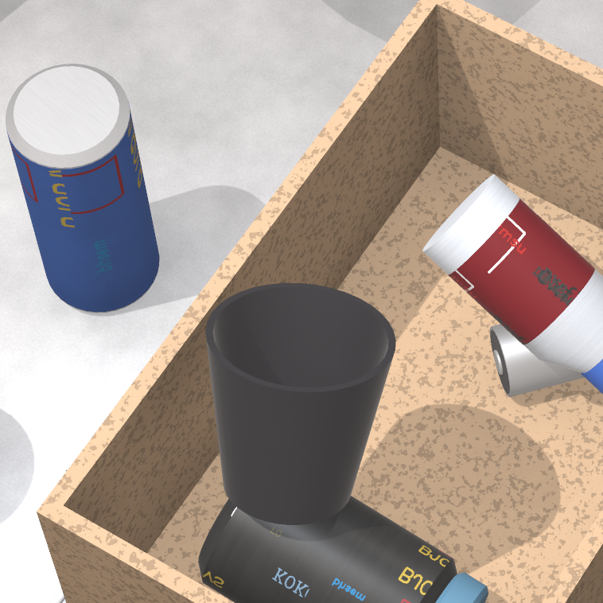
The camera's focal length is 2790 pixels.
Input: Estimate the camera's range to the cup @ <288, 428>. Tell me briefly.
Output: It's roughly 1.096 m from the lens.
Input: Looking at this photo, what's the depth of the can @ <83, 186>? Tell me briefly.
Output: Its depth is about 1.191 m.
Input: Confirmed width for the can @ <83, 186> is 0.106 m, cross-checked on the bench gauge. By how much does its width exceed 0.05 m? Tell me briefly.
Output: That comes to 0.056 m.
